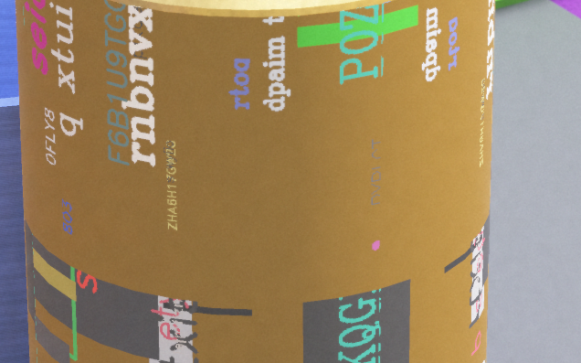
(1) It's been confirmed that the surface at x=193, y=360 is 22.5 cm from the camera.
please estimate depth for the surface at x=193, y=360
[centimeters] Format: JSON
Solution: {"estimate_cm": 22.5}
